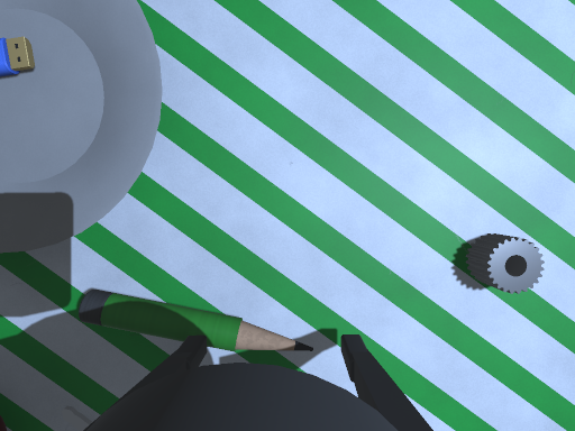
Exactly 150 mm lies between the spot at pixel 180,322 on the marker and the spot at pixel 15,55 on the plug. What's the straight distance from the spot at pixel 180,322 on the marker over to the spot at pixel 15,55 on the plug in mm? From what you told me, 150 mm.
